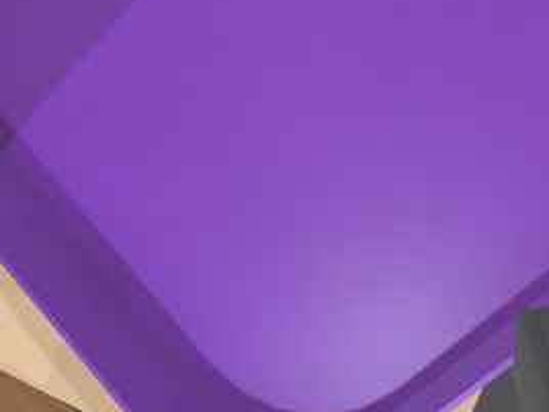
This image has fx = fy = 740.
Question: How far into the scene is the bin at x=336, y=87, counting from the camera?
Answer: ~310 millimeters.

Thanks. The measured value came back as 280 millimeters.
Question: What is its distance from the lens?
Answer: 280 millimeters.

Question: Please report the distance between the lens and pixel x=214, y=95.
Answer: ~297 millimeters.

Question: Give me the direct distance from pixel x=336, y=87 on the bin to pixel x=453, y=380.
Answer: ~116 millimeters.

